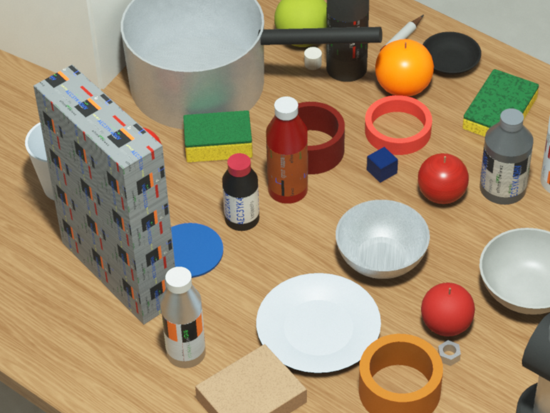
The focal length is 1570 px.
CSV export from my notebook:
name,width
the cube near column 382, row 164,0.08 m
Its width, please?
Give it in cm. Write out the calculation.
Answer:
Real size ≈ 8.0 cm (given)
There's nothing to calculate: the width is 8.0 cm.
